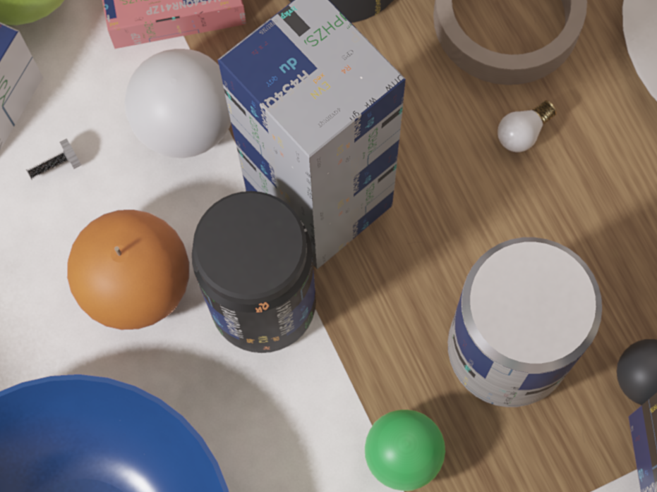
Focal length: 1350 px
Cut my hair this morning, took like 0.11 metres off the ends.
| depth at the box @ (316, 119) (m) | 0.65 |
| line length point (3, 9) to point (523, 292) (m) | 0.37 |
